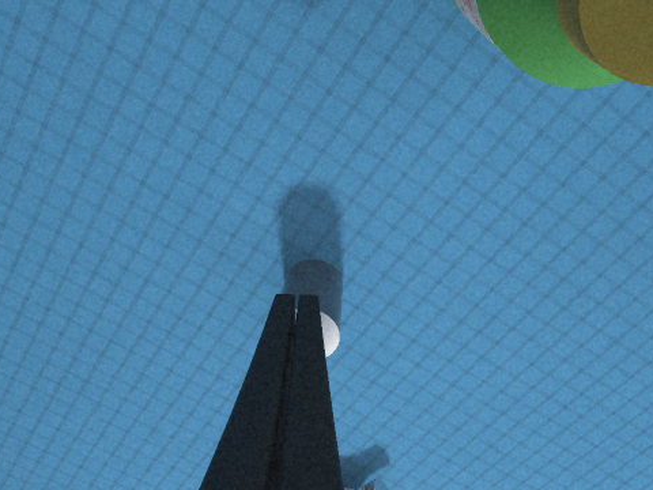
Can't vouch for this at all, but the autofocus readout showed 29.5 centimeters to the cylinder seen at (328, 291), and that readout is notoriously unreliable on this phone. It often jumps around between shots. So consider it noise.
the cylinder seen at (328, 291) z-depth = 22.4 centimeters
